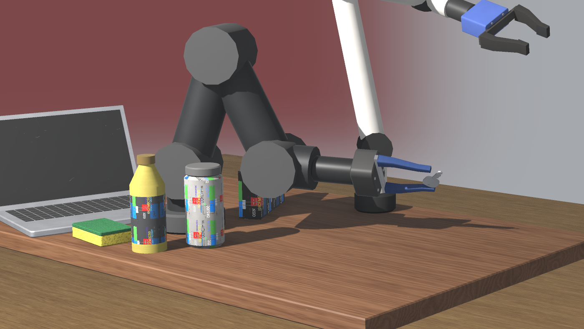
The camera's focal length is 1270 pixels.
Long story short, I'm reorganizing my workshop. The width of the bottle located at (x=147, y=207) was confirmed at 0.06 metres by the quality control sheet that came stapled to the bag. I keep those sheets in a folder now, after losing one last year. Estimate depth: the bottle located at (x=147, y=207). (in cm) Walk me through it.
Real size: about 6.0 cm, as given
Edge pixels: (130, 204), (165, 202)
Size in pixels = sqrt((165 - 130)^2 + (204 - 202)^2) = 35 px
Distance = focal length * real size / size in pixels = 1270 * 6.0 / 35 = 217.7 cm
